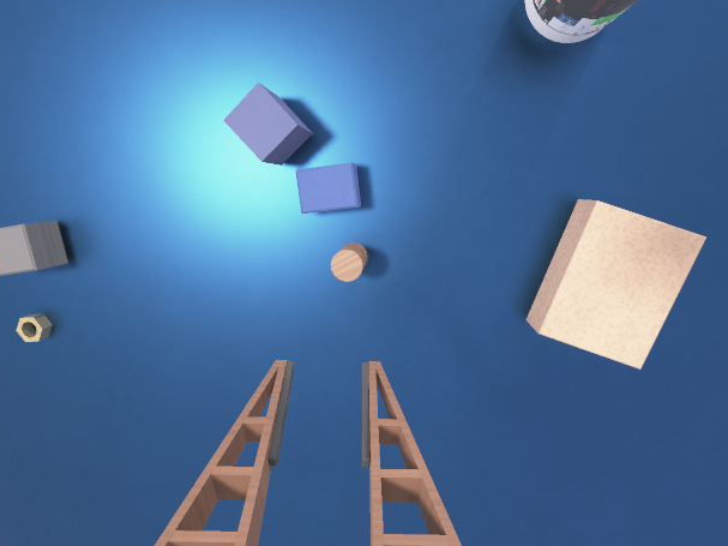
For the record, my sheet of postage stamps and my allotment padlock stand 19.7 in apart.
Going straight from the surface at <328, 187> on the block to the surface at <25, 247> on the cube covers 8.3 in.
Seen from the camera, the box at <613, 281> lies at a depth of 10.8 in.
